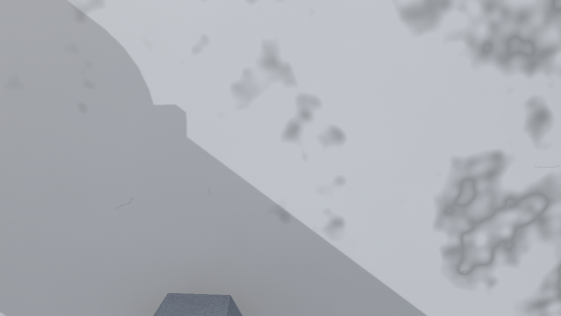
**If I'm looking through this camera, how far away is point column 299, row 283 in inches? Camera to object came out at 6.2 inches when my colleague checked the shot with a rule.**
It's 6.2 inches away.

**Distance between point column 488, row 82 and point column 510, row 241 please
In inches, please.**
I get 2.3 inches.

